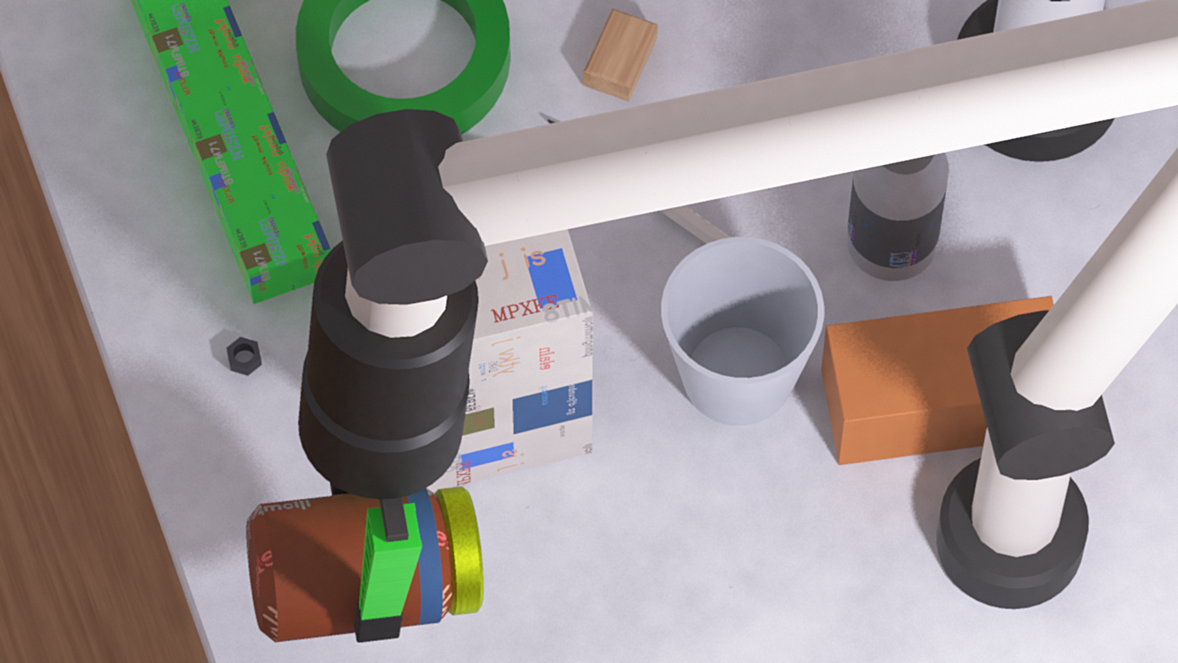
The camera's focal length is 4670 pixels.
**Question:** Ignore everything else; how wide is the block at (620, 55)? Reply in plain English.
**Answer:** The block at (620, 55) has a width of 0.03 m.

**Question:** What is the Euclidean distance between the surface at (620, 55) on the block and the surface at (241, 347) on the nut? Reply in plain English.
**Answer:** A string stretched from the surface at (620, 55) on the block to the surface at (241, 347) on the nut would measure 0.25 m.

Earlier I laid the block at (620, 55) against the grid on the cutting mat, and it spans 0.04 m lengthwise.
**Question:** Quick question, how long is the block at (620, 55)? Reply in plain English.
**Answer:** Along its longest axis, the block at (620, 55) measures 0.04 m.

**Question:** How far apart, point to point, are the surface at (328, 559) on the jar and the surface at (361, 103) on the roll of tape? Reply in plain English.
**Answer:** The 3D distance between the surface at (328, 559) on the jar and the surface at (361, 103) on the roll of tape comes to 0.31 m.

